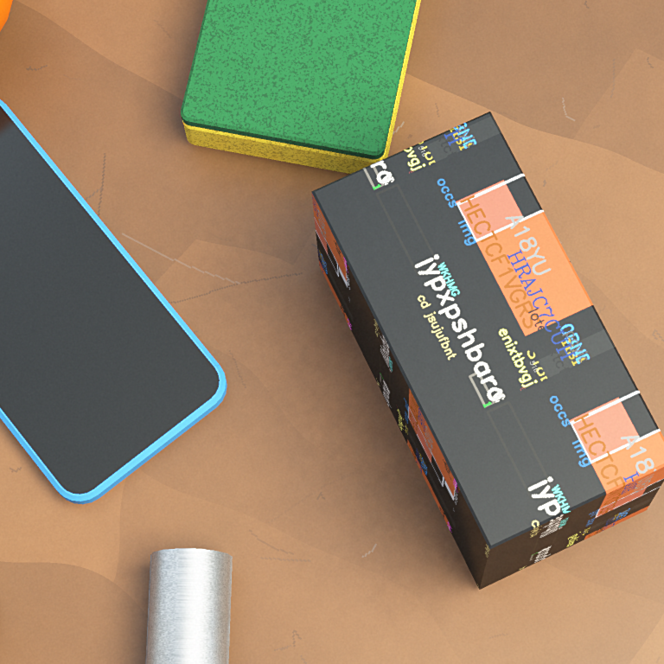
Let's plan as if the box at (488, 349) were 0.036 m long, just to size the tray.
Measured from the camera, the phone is 0.705 m away.
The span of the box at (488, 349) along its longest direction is 0.141 m.
